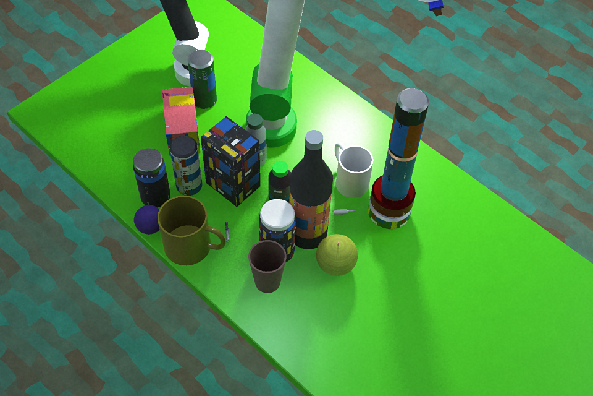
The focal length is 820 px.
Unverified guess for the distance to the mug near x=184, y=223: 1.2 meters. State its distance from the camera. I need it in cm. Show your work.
Real size ≈ 10.0 cm
Edges: (162, 243), (207, 217)
Size in pixels = √((207 - 162)² + (243 - 217)²) = 52 px
Distance = focal length · real size / size in pixels = 820 · 10.0 / 52 = 157.7 cm
